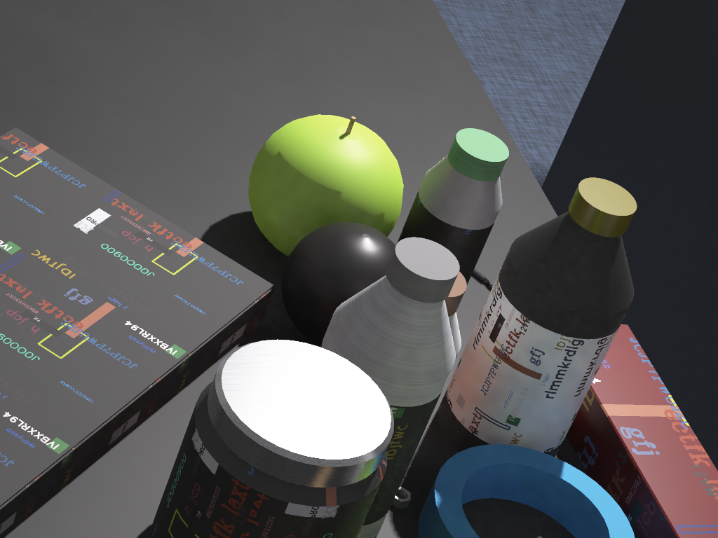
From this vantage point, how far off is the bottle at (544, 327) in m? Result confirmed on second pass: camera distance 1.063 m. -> 1.063 metres.
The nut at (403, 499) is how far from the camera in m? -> 1.066 metres.
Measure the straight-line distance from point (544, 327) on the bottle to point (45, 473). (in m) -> 0.253 metres.
